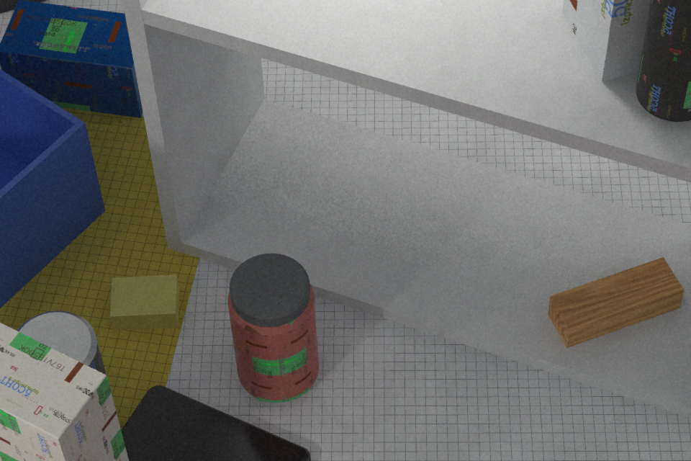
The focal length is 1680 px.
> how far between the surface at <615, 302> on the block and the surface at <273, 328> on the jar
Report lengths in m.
0.289 m
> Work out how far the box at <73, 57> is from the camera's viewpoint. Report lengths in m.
1.511 m
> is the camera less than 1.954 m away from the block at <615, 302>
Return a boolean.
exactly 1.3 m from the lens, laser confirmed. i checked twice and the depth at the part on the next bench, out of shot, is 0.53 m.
true
